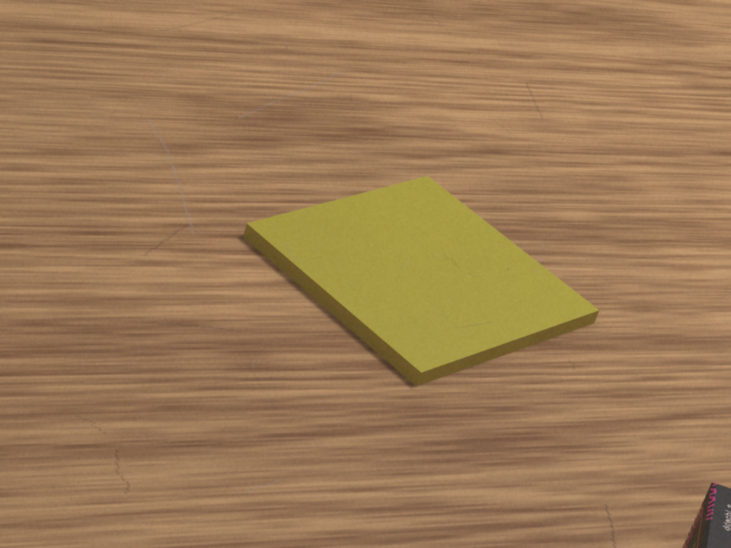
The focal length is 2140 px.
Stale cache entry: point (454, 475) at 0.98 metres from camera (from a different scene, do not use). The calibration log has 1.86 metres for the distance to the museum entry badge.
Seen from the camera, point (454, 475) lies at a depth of 0.504 metres.
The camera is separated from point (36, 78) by 0.606 metres.
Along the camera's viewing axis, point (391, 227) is 0.58 metres out.
